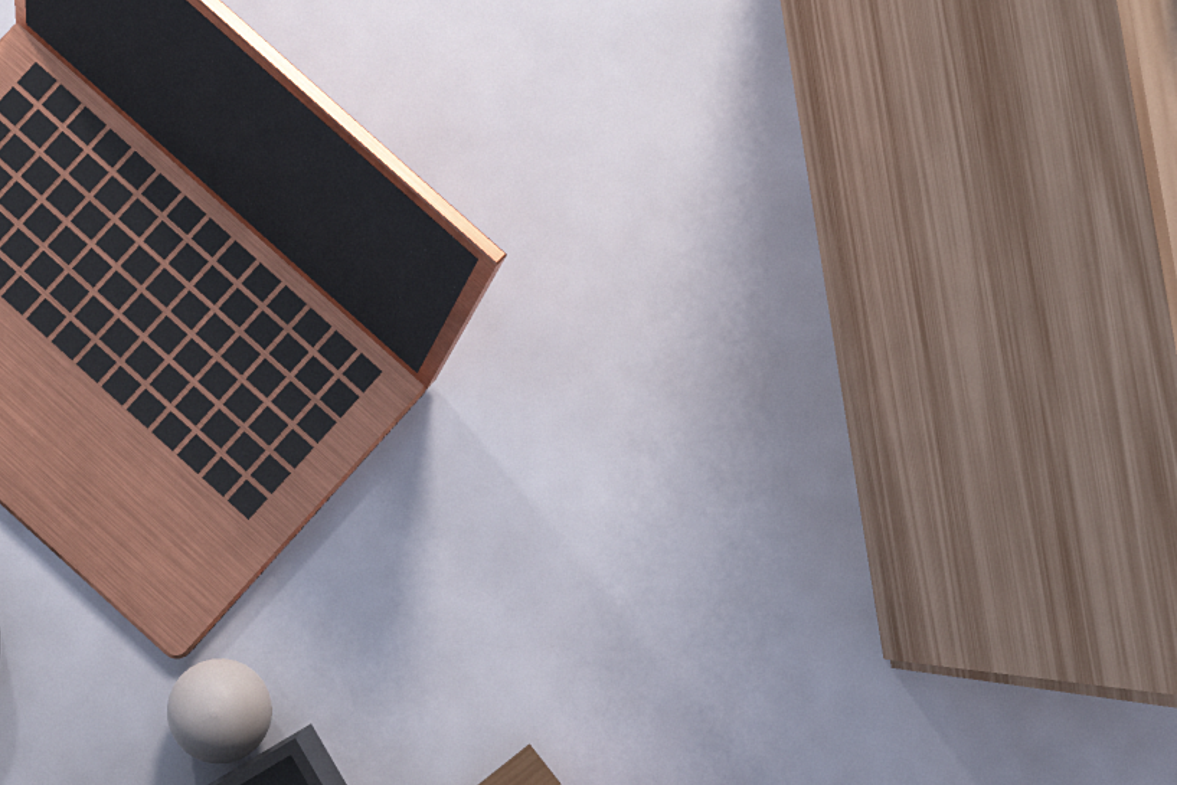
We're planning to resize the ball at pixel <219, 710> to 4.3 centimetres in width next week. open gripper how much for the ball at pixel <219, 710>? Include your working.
Distance from the camera ~ 105.5 cm
Endpoints: (167, 710), (271, 710)
Apparent size = 271 - 167 = 104 px
Focal length ~ 1980 px
Real size = distance from the camera * apparent size / focal length = 105.5 * 104 / 1980 = 5.5 cm
